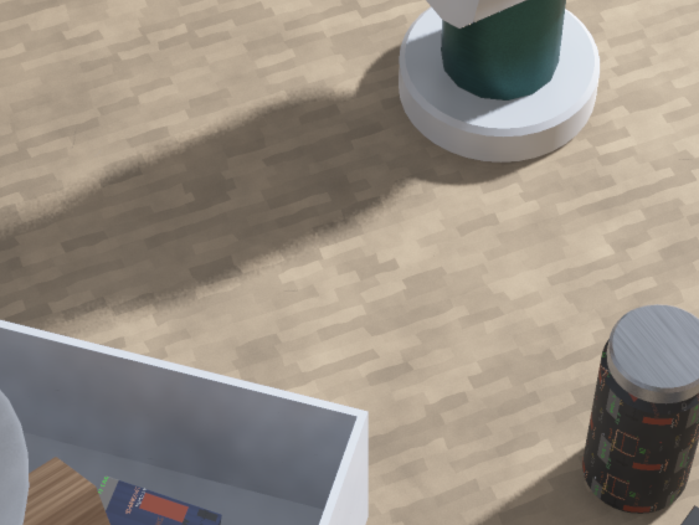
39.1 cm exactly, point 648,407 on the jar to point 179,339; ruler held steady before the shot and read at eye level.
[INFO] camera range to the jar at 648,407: 123.6 cm.
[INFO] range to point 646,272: 148.1 cm.
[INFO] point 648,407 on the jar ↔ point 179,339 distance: 39.1 cm.
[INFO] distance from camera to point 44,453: 138.1 cm.
